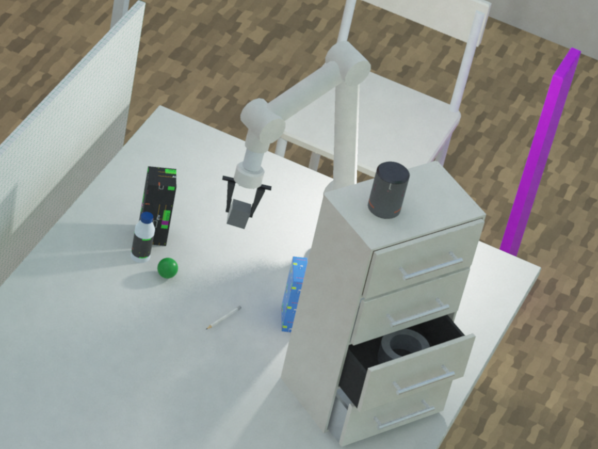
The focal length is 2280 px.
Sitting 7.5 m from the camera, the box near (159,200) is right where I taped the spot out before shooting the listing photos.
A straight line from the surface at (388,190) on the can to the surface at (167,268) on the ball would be 1.1 m long.
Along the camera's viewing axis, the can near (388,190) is 6.6 m out.
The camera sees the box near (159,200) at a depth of 7.5 m.
